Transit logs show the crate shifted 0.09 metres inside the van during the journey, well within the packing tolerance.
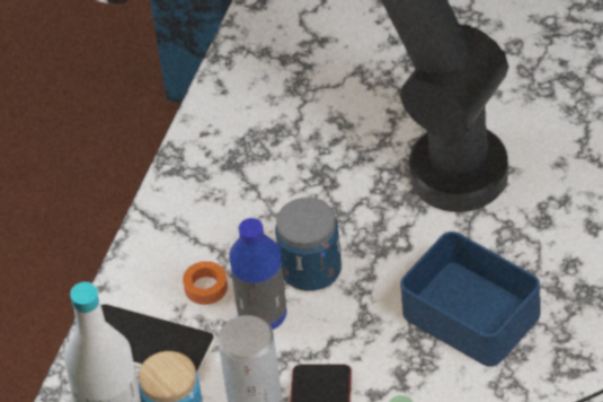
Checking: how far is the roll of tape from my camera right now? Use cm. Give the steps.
Physical size ≈ 5.4 cm
Opposite edges: (183, 282), (227, 282)
Apparent size = 227 − 183 = 44 px
Focal length ≈ 3180 px
Depth = focal length × physical size ÷ apparent size = 3180 × 5.4 ÷ 44 = 390.3 cm
